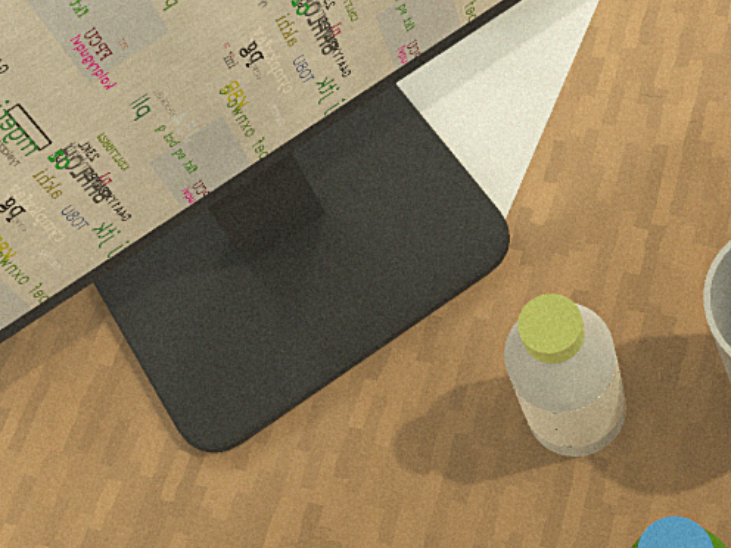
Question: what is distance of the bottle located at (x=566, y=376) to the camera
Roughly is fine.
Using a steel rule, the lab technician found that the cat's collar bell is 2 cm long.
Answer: ~64 cm

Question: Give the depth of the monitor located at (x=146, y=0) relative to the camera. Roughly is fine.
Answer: ~59 cm

